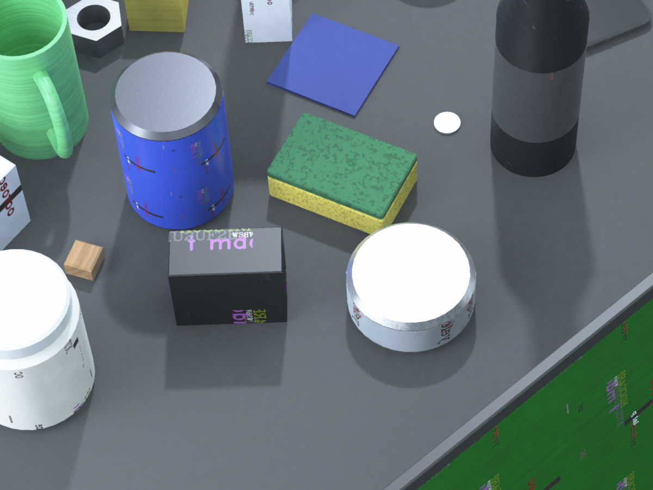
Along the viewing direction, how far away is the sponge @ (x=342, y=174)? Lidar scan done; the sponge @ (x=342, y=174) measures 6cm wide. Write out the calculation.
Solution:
True span = 6.0 cm (given)
Edges: (326, 216), (358, 132)
Span in the image = √((358 − 326)² + (216 − 132)²) = 90 px
Focal length ≈ 2090 px
Distance = focal length × true span ÷ span in the image = 2090 × 6.0 ÷ 90 = 139.3 cm
